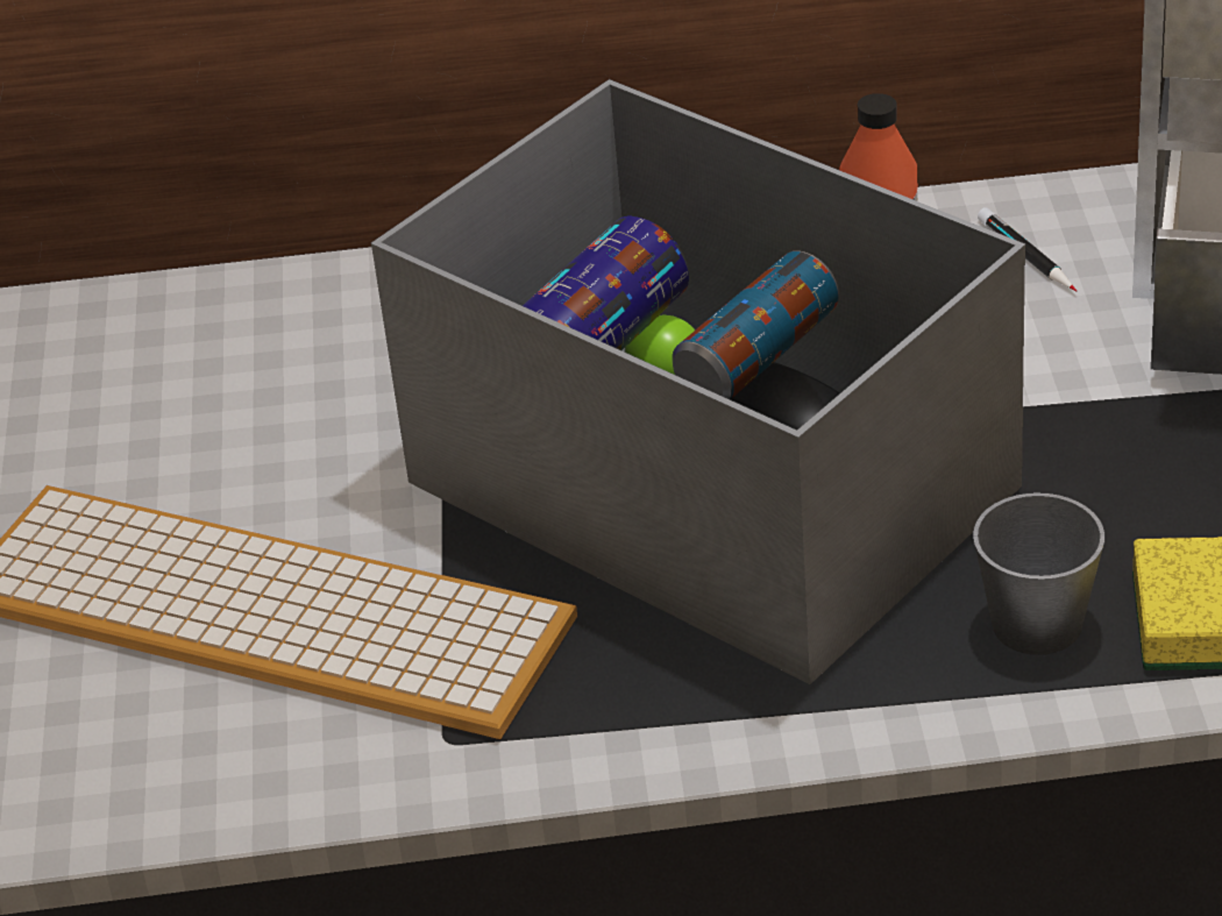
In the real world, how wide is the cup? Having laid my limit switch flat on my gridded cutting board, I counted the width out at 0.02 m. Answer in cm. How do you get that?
Distance ≈ 202.3 cm
Endpoints: (983, 585), (1099, 560)
Apparent span = √((1099 − 983)² + (585 − 560)²) = 119 px
Focal length ≈ 2970 px
Real span = distance × apparent span ÷ focal length = 202.3 × 119 ÷ 2970 = 8.1 cm
